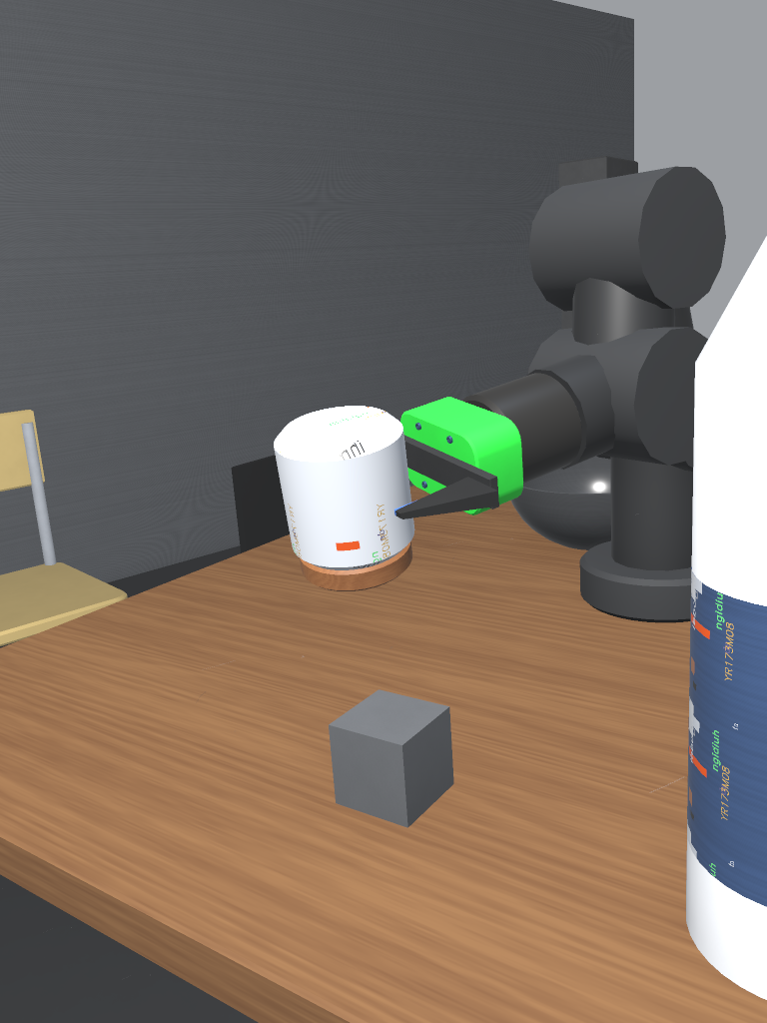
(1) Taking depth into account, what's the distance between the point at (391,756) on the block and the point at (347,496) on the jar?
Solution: A string stretched from the point at (391,756) on the block to the point at (347,496) on the jar would measure 6 inches.
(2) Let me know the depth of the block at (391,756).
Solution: The scene depth at the block at (391,756) is 18 inches.
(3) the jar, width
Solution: In reality, the jar is 3 inches wide.
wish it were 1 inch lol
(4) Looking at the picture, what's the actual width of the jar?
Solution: The span of the jar from edge to edge is 3 inches.
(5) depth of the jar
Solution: In camera coordinates, the jar has a depth of 20 inches.
